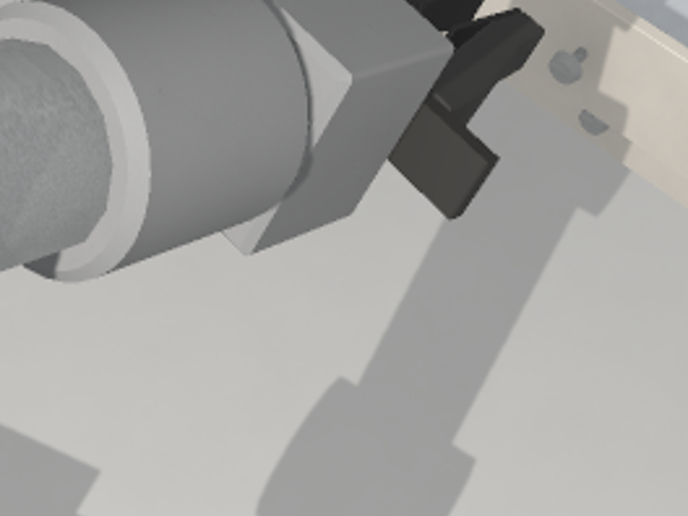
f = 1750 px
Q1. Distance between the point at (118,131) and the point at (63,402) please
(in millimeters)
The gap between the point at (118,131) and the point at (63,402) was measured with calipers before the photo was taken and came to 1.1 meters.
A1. 1100mm

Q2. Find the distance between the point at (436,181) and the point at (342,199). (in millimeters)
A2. About 19mm

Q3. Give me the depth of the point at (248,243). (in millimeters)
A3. About 339mm

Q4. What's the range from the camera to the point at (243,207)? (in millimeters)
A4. About 316mm

